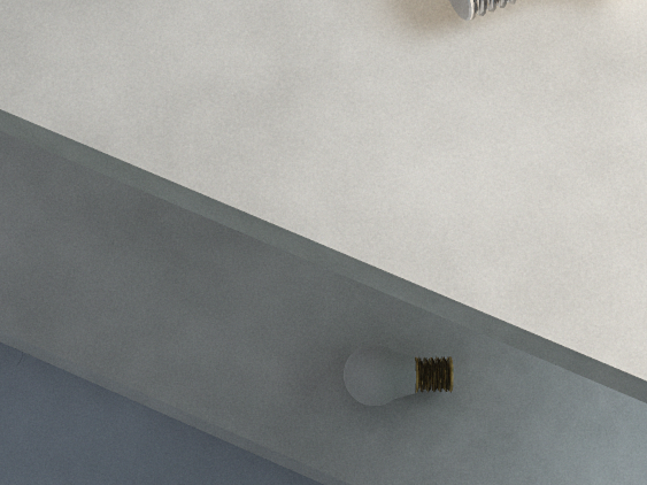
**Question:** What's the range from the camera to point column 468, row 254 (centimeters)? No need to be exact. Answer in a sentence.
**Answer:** Point column 468, row 254 sits about 52 cm away.

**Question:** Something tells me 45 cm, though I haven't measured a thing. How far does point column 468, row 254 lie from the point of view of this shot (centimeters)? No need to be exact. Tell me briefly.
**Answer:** Depth: 52 cm.

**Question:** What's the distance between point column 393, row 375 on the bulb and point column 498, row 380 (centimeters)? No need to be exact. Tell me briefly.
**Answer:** Roughly 5 cm.

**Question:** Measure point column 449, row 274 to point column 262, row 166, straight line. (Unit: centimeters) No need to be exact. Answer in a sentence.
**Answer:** I get 6 cm.

